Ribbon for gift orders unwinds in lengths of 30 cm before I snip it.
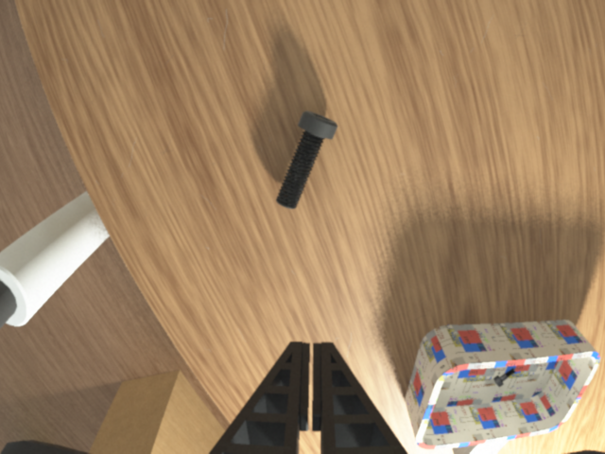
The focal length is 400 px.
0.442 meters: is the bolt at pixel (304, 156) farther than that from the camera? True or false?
False
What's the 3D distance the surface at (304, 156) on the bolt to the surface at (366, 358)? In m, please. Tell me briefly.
Straight line: 0.246 meters.
